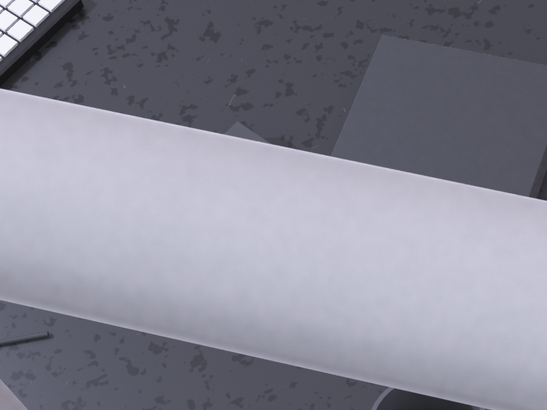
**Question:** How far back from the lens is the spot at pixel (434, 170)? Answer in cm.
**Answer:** 135.1 cm

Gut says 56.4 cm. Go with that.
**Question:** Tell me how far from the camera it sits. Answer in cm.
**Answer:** 135.1 cm

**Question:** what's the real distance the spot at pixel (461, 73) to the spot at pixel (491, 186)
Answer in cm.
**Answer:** 11 cm

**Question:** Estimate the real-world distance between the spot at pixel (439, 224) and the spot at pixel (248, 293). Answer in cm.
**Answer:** 7.2 cm

